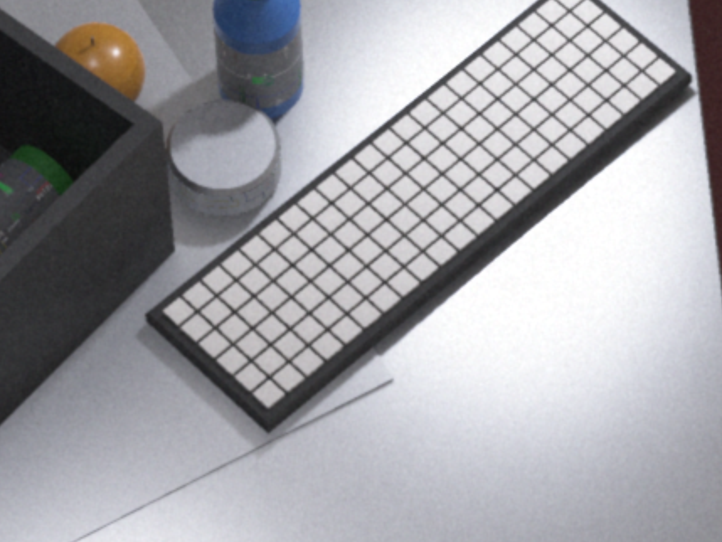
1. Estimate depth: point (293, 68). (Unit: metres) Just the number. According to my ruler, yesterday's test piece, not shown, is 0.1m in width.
2.84
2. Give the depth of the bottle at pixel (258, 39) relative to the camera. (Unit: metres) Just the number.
2.79
